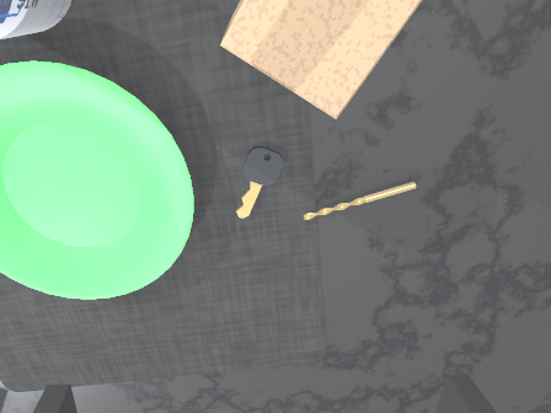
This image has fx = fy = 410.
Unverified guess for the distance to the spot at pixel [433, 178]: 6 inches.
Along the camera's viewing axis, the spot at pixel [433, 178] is 10 inches out.
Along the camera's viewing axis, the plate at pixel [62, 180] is 9 inches out.
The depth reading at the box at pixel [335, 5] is 4 inches.
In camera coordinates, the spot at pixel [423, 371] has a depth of 13 inches.
